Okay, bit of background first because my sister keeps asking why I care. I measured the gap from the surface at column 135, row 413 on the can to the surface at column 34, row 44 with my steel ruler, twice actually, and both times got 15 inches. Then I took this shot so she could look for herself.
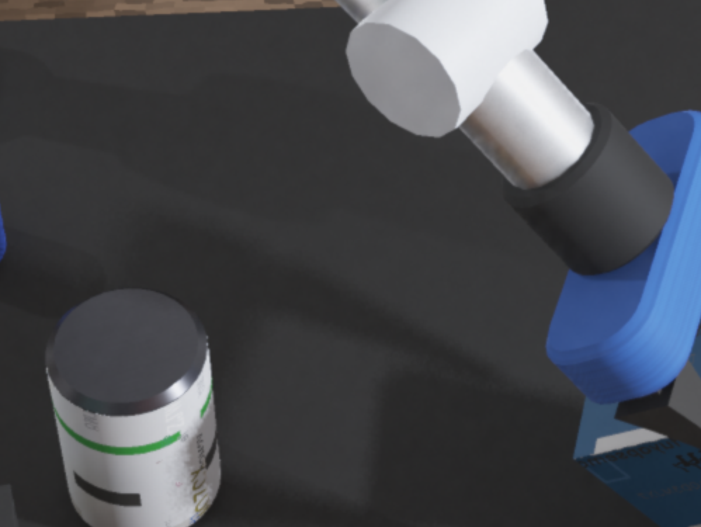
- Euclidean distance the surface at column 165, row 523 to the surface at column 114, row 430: 3 inches
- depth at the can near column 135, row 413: 43 inches
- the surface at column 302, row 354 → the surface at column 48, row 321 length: 5 inches
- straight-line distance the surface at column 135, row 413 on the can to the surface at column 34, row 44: 15 inches
